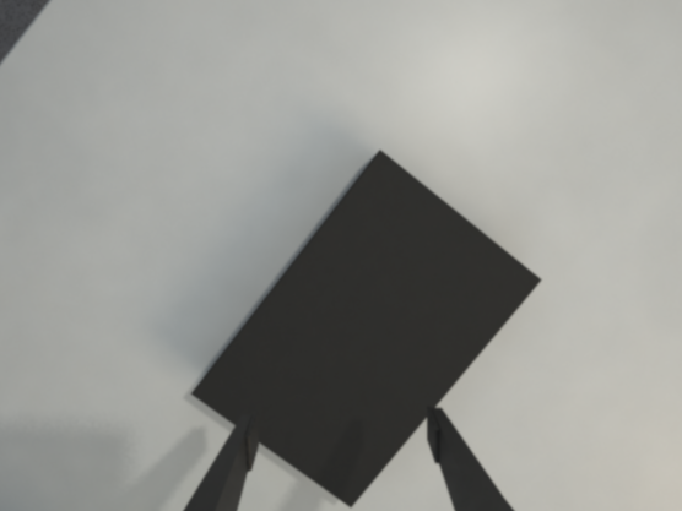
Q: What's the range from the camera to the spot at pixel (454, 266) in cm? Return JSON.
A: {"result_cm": 23.7}
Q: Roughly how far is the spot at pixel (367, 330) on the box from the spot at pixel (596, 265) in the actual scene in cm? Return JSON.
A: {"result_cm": 11.9}
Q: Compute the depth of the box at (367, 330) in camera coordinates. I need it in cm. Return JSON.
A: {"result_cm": 24.1}
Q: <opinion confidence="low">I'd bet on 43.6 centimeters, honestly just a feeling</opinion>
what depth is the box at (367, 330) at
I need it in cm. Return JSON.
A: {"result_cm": 24.1}
